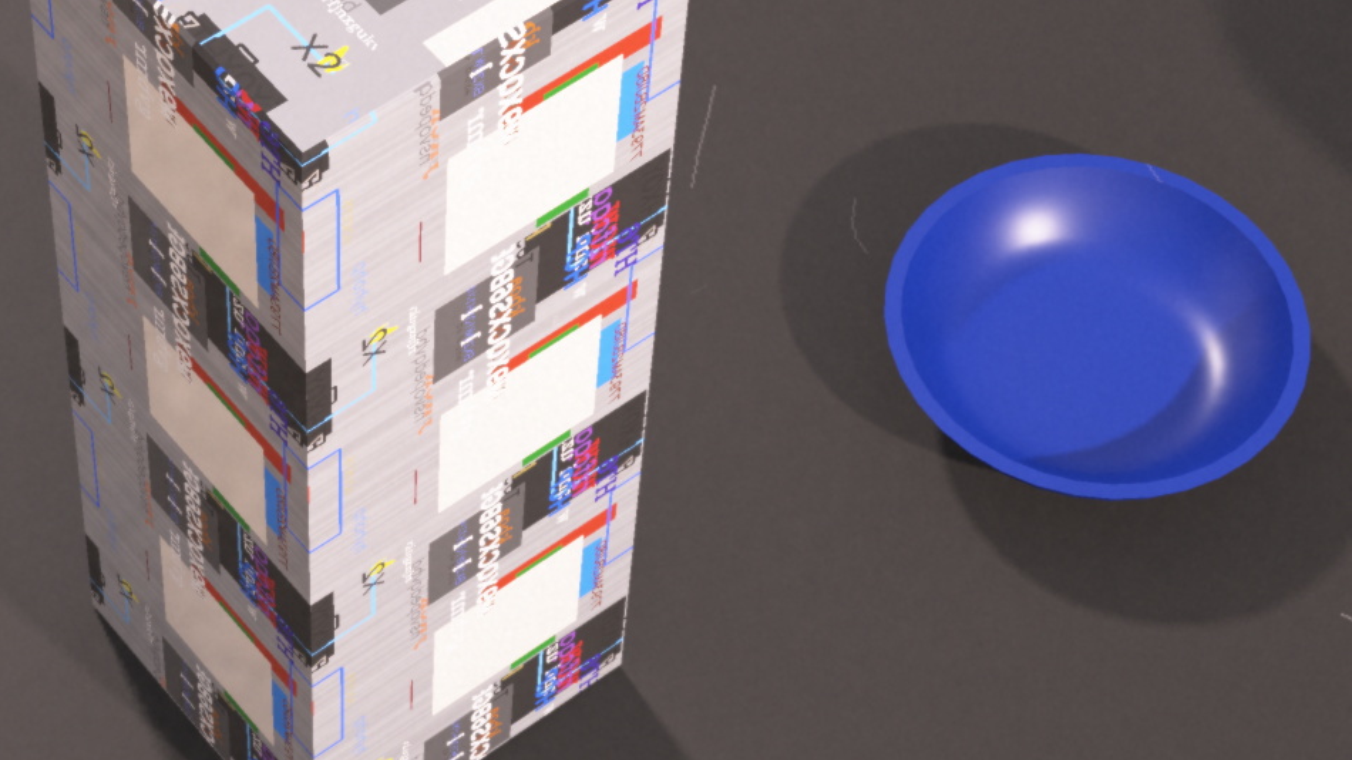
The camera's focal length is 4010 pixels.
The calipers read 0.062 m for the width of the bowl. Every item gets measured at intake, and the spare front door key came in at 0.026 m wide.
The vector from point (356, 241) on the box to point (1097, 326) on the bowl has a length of 0.196 m.
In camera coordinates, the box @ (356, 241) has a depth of 0.444 m.
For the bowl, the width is 0.062 m.
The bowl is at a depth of 0.604 m.
